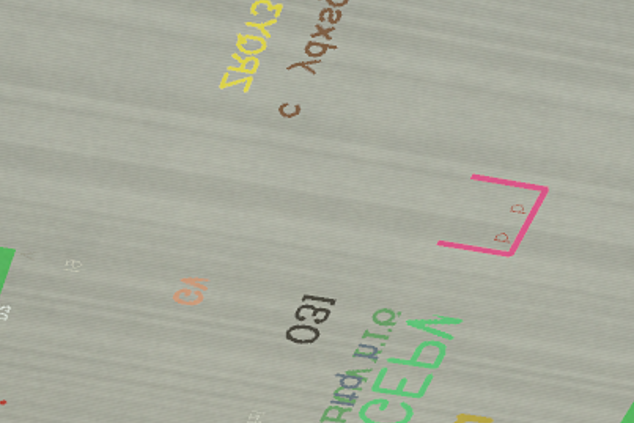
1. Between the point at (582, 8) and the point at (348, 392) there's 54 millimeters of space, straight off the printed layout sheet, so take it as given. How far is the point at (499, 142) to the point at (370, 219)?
15 millimeters
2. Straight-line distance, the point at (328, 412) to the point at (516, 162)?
39 millimeters
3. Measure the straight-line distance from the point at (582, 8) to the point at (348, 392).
54 millimeters
